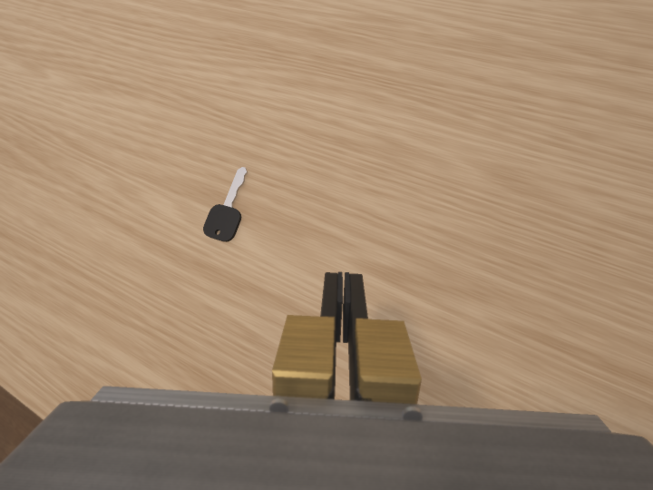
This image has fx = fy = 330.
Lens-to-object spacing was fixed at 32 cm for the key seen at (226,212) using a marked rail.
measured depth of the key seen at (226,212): 32 cm
